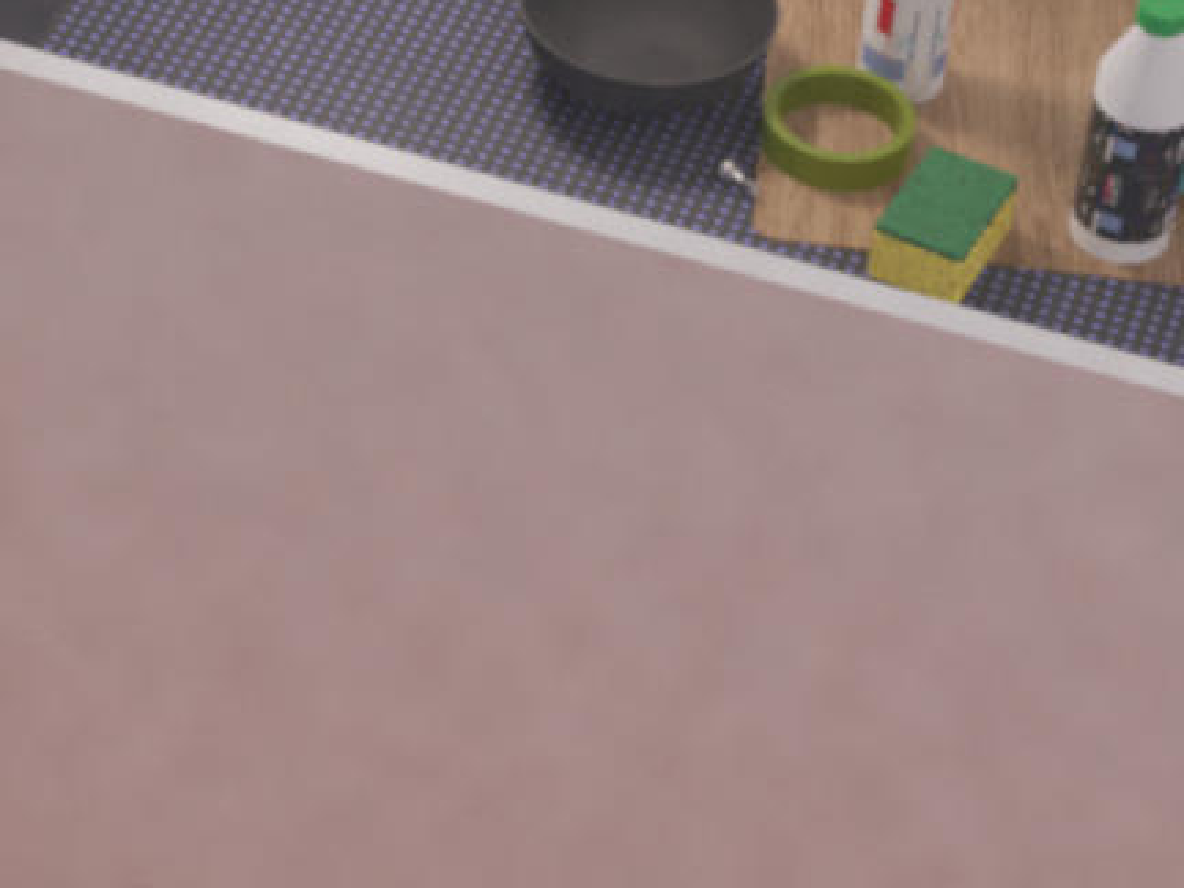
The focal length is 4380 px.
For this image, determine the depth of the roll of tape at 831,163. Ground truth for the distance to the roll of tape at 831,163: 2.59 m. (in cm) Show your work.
Distance from the camera ≈ 259.0 cm (your figure)
So the depth is 259.0 cm.
